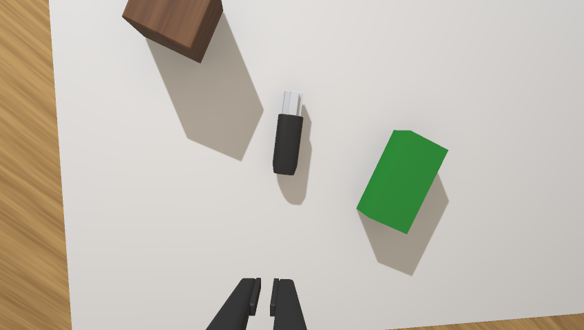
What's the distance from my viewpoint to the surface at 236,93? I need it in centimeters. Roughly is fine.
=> Its depth is about 20 cm.
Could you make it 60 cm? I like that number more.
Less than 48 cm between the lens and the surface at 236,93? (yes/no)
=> Yes.
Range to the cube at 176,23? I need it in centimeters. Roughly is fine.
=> Approximately 15 cm.
